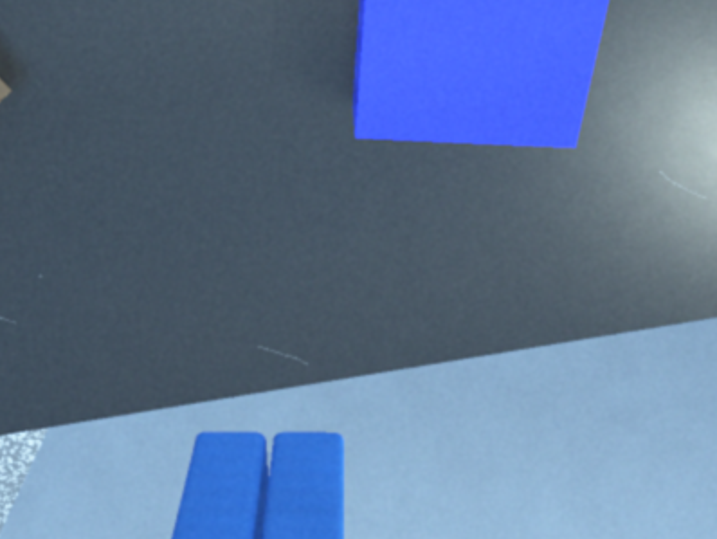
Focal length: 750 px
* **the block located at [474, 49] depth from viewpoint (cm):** 24.8
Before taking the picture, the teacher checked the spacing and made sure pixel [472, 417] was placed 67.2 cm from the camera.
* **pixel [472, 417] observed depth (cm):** 67.2
